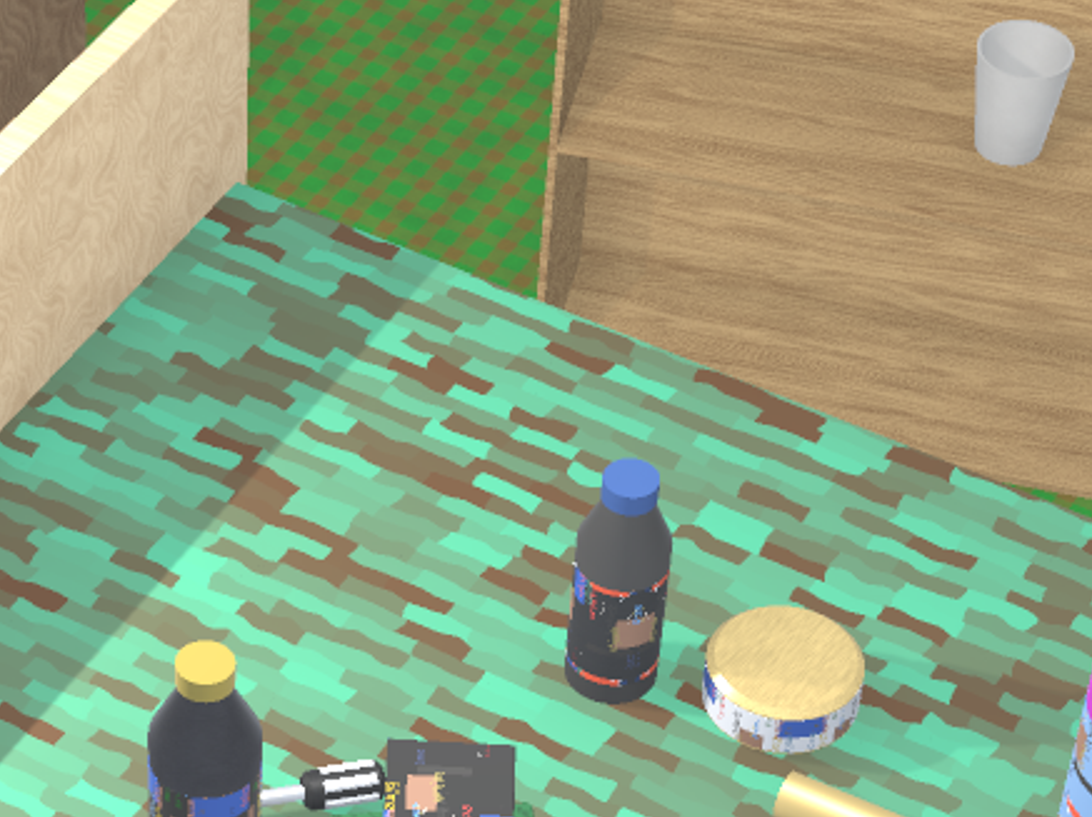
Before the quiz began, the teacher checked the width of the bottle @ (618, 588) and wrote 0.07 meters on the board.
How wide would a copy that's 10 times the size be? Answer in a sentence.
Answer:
That would be 0.7 meters.
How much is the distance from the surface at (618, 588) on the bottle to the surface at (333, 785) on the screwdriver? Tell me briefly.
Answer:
0.26 meters
